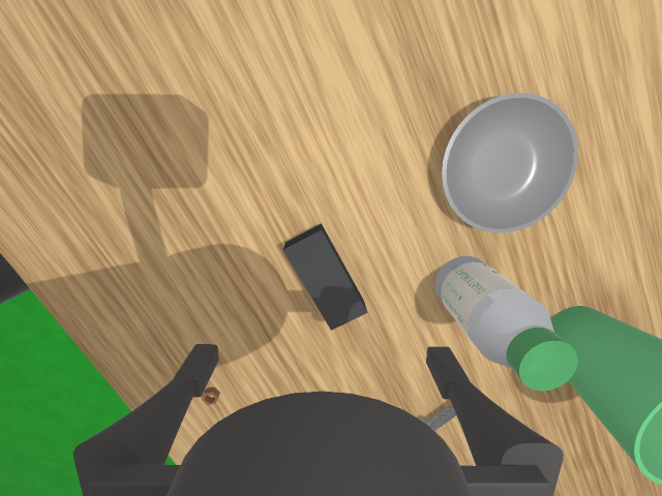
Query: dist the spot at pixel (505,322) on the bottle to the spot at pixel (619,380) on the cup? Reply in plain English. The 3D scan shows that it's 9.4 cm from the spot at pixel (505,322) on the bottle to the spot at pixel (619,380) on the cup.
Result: Measured in 3D, the distance from the spot at pixel (505,322) on the bottle to the spot at pixel (619,380) on the cup is 9.4 cm.
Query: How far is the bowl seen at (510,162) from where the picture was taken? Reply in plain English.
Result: The range from the camera to the bowl seen at (510,162) is 24.8 cm.
